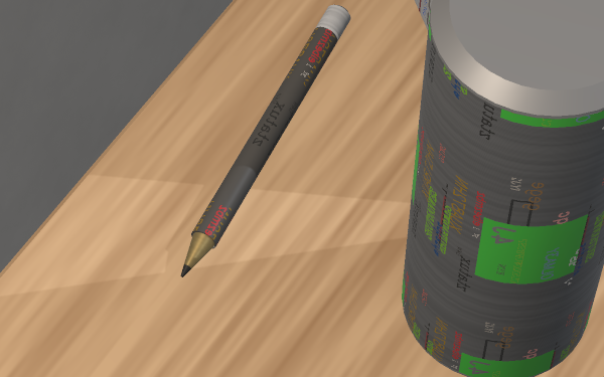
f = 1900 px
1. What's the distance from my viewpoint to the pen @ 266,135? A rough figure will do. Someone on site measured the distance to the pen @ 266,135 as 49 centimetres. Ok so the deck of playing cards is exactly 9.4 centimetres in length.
49 centimetres.
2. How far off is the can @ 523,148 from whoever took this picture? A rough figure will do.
37 centimetres.
